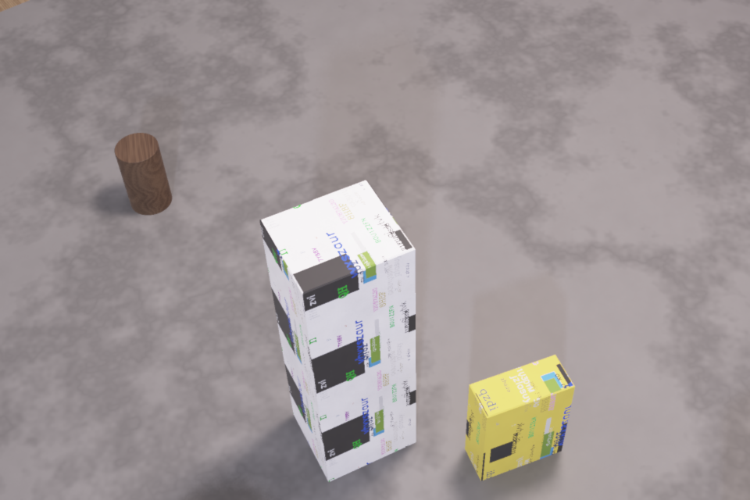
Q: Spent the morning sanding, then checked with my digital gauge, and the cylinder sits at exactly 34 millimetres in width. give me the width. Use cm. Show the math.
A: Physical size ≈ 3.4 cm, as given
There's nothing to calculate: the width is 3.4 cm.
